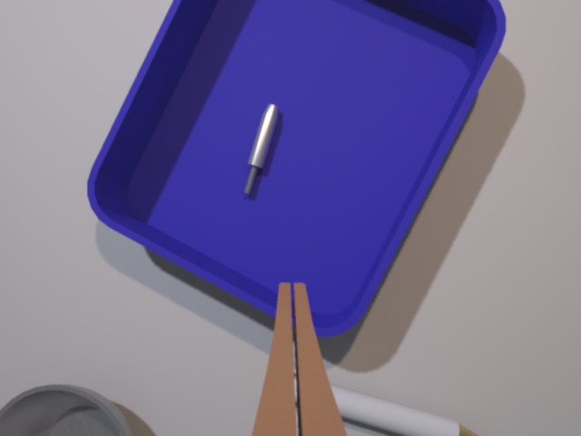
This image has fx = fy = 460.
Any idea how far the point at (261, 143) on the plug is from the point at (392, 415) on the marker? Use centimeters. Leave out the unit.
17.6
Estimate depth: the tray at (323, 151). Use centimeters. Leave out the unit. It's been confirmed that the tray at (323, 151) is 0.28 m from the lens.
28
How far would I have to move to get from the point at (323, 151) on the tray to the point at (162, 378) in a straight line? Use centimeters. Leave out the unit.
17.6
